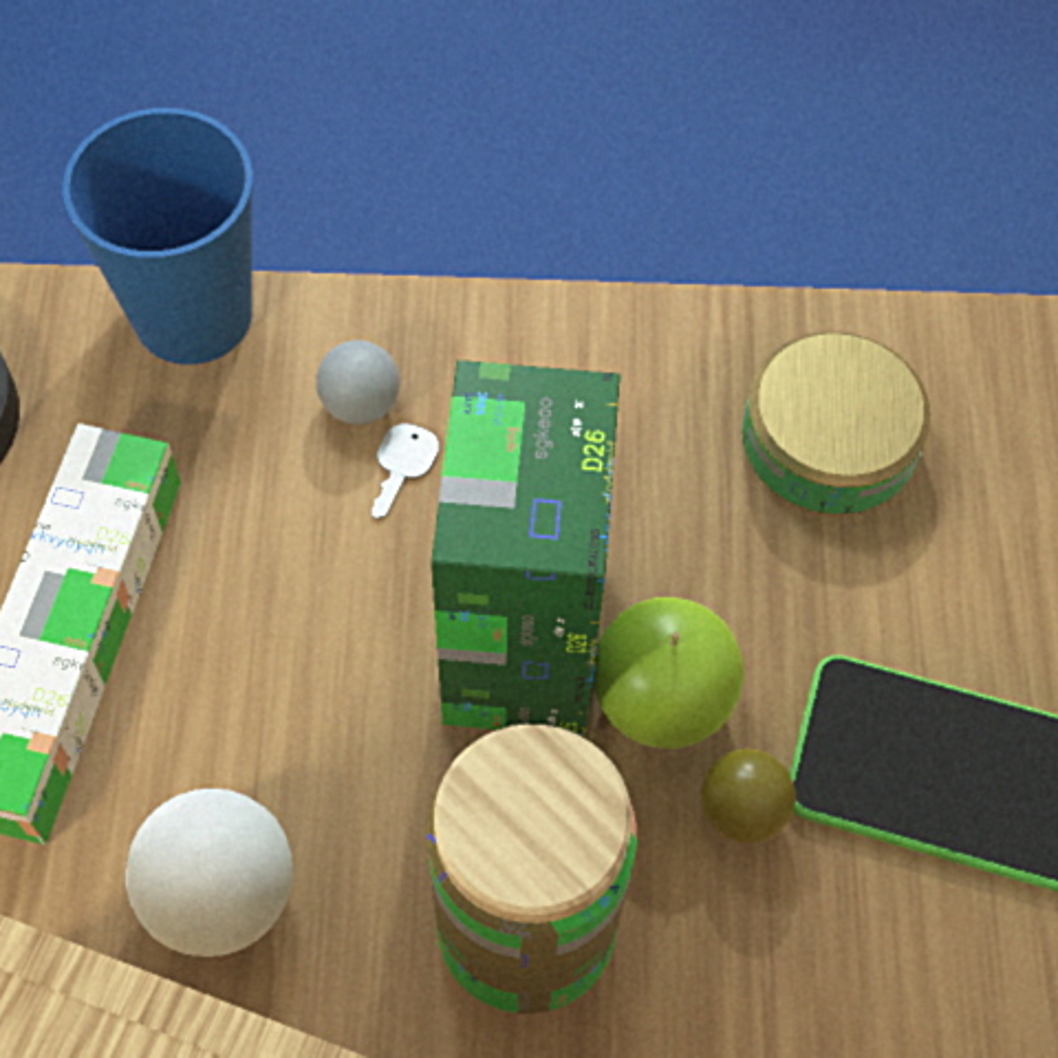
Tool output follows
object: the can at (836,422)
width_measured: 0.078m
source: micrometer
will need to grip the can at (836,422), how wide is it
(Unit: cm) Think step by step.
Real size = 7.8 cm (as stated)
No estimate is needed, so the answer is 7.8 cm.
